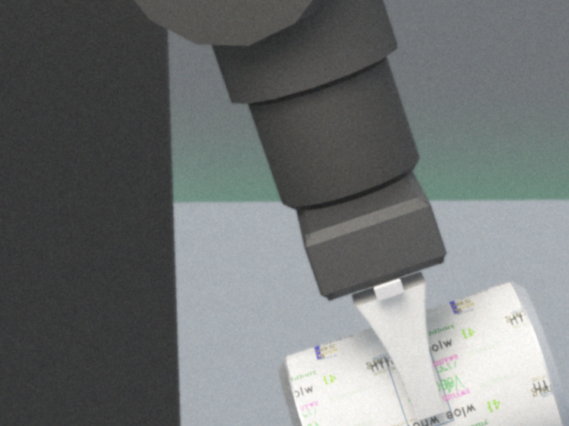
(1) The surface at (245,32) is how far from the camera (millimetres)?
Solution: approx. 781 mm
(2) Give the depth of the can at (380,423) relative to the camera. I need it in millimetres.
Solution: approx. 829 mm
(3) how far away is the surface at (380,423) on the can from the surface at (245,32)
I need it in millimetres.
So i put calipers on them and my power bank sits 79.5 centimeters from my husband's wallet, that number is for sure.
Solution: approx. 172 mm
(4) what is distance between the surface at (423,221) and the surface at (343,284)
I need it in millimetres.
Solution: approx. 40 mm
